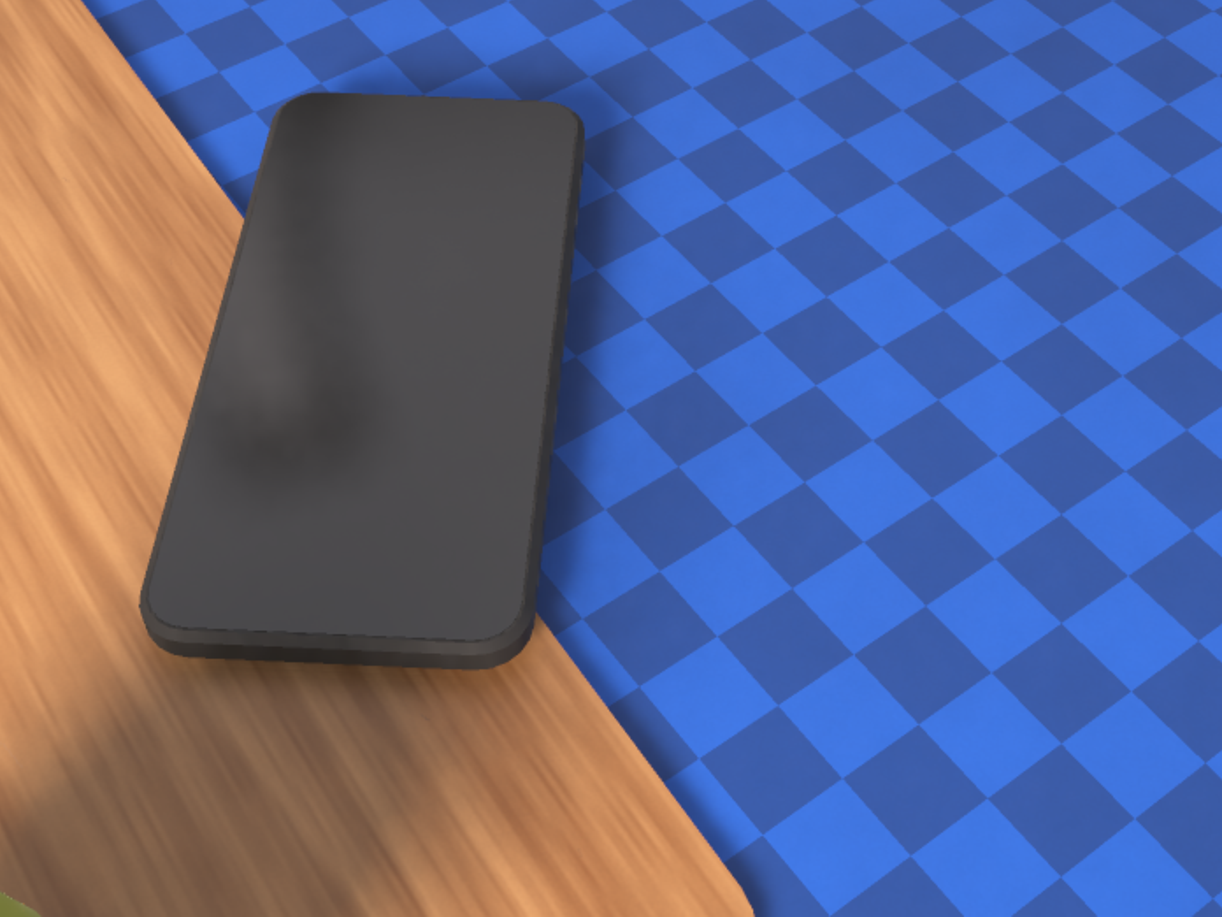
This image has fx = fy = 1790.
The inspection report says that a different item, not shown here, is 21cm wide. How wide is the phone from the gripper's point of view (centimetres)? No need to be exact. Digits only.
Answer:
7
